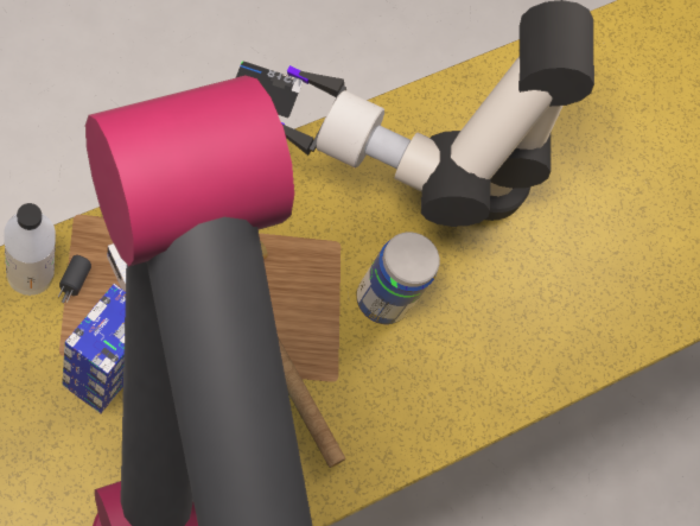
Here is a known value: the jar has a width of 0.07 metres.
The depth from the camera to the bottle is 1.47 metres.
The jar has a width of 0.07 metres.
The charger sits 1.57 metres from the camera.
